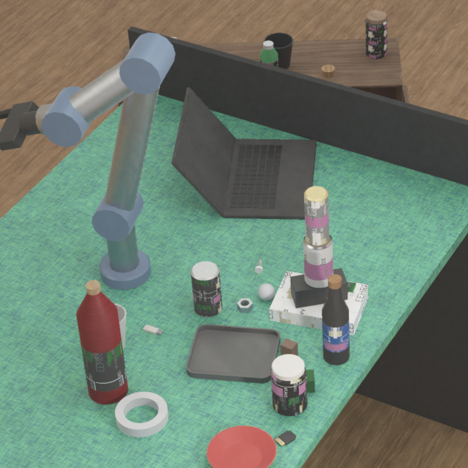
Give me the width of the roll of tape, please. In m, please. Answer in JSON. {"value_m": 0.11}
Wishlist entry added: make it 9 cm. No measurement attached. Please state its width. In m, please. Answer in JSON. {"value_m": 0.11}
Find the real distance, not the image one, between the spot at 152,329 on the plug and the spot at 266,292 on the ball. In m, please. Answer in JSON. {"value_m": 0.28}
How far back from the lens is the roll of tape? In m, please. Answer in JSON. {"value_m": 3.5}
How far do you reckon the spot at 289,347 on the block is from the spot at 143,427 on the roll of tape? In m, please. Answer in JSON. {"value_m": 0.38}
